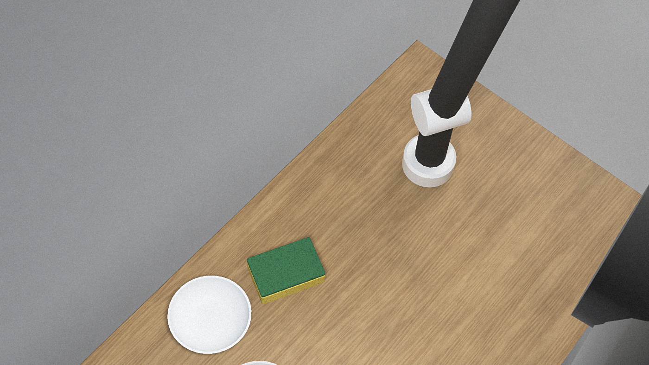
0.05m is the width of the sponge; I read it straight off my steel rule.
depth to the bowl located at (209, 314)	1.05m
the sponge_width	0.05m
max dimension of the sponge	0.07m
